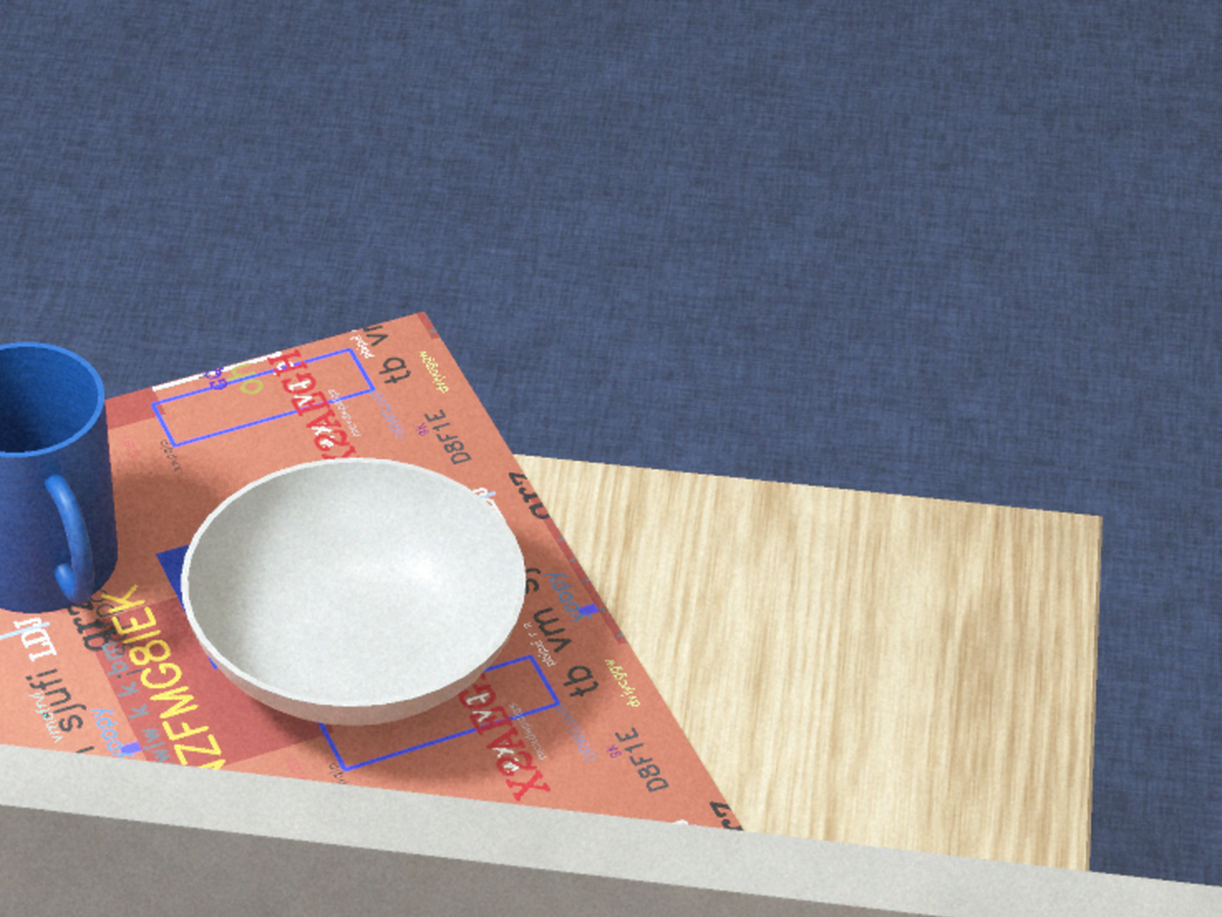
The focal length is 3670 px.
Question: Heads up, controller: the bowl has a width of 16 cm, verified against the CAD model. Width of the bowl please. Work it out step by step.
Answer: Physical span = 16.0 cm (your figure)
So the width is 16.0 cm.
